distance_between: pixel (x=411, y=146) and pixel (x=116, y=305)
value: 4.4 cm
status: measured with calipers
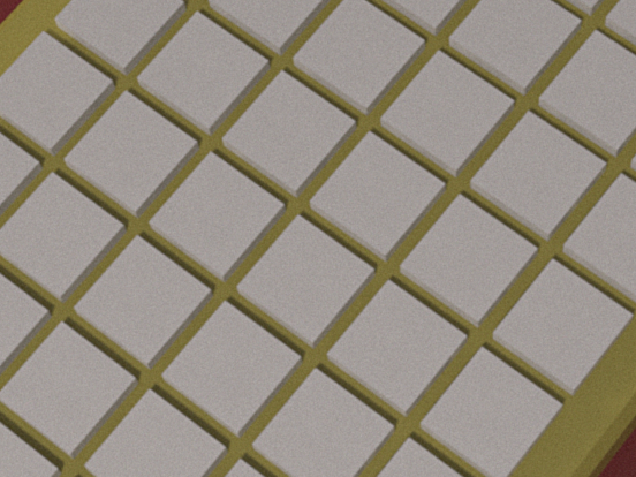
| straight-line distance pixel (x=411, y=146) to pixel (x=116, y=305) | 4.4 cm. |
